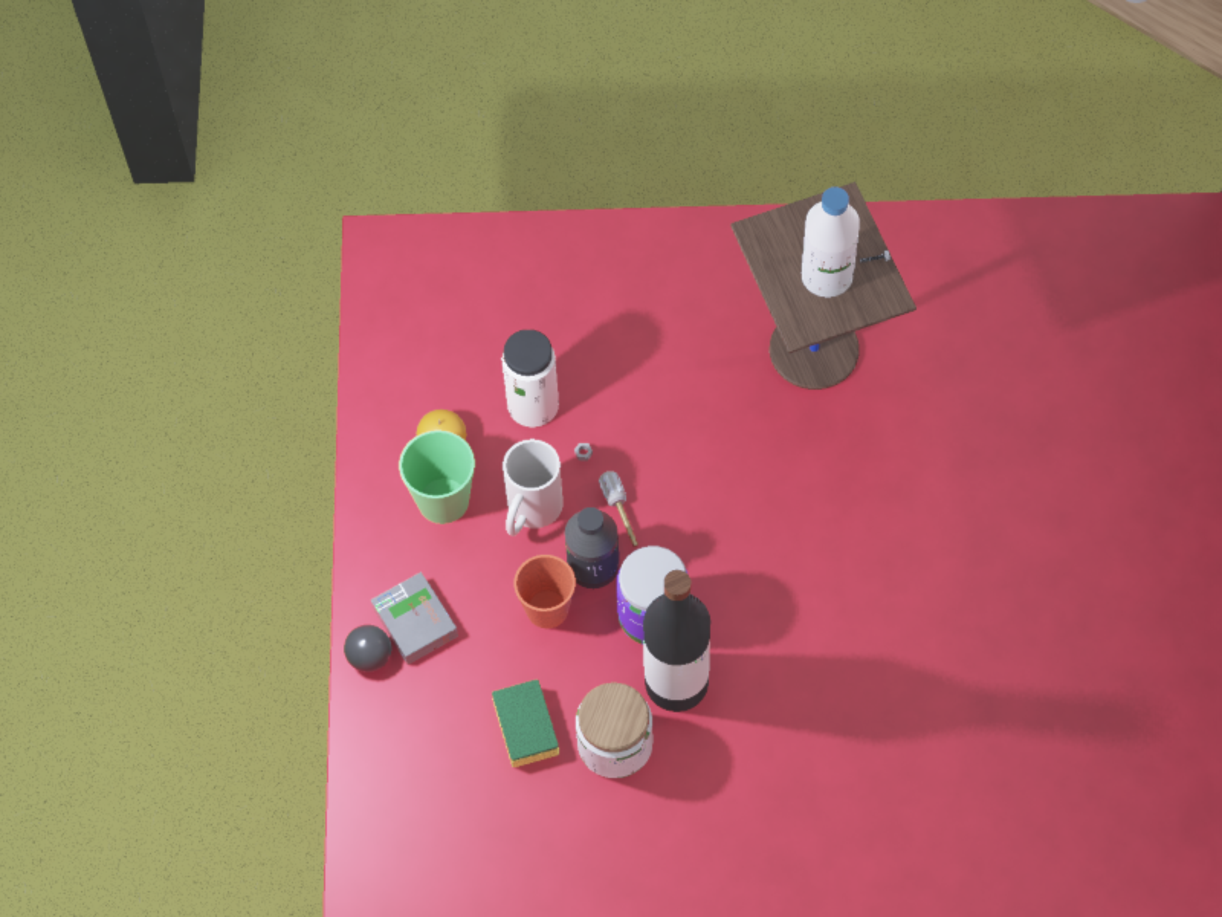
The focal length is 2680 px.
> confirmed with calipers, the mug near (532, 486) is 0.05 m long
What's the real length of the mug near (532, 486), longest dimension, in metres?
0.05 m
